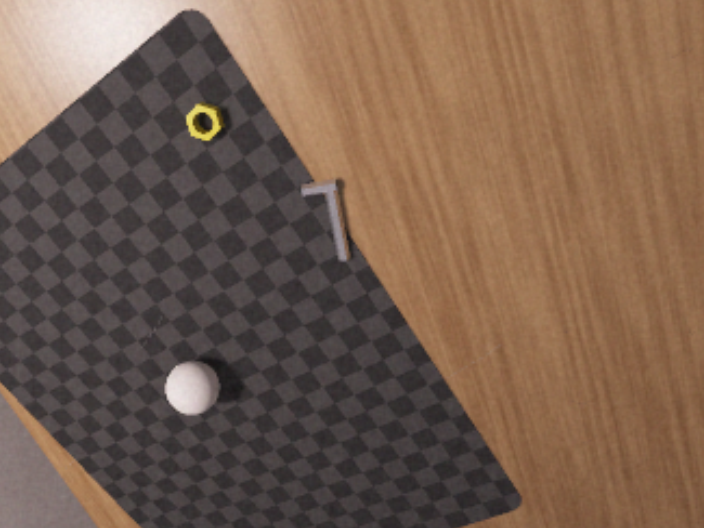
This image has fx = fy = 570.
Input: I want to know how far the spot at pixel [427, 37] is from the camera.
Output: Roughly 33 cm.
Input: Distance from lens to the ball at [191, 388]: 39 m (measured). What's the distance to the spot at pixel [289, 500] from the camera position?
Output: Roughly 48 cm.
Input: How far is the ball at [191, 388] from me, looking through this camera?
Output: It looks closer to 39.3 cm, so I'd double-check that 39 m.
